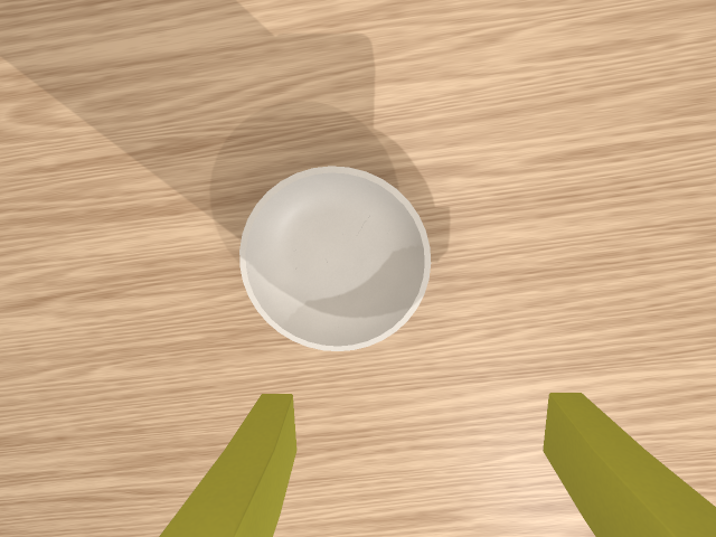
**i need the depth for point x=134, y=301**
23 centimetres

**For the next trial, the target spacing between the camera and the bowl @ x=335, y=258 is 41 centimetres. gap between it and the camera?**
21 centimetres

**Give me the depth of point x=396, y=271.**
21 centimetres

